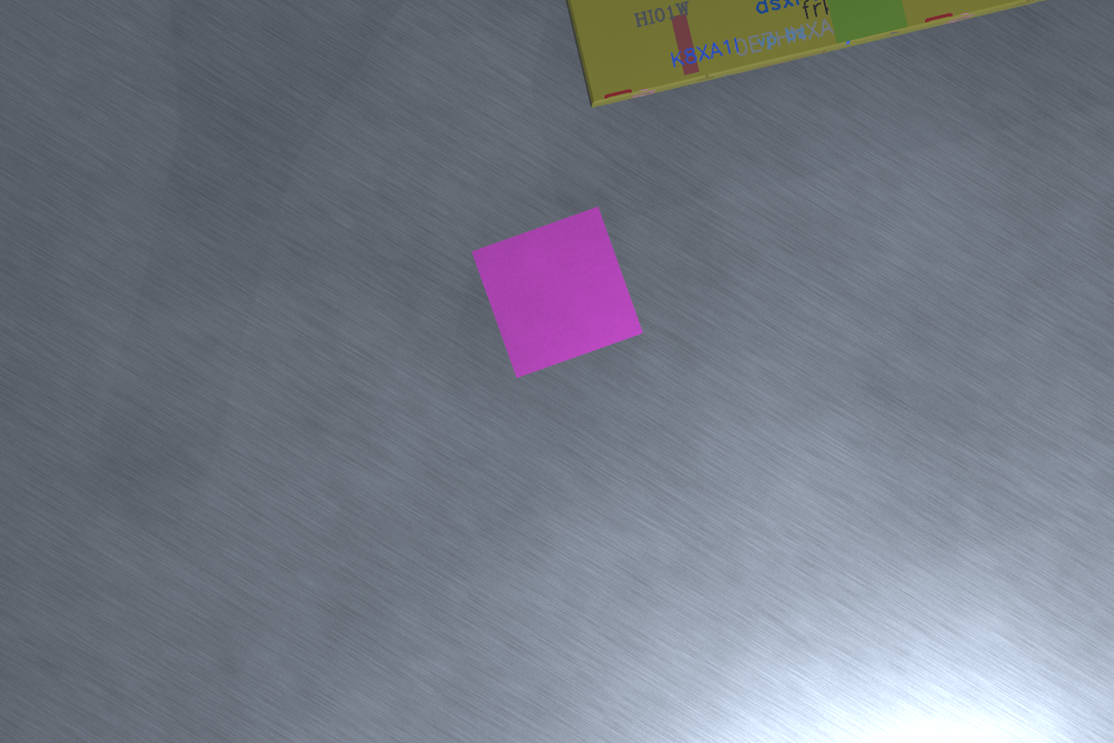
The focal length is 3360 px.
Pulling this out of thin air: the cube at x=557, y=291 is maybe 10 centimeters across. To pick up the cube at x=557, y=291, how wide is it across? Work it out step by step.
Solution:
Distance ≈ 103.8 cm
Edge pixels: (494, 314), (620, 269)
Apparent size = √((620 − 494)² + (314 − 269)²) = 134 px
Real size = distance × apparent size / focal length = 103.8 × 134 / 3360 = 4.1 cm
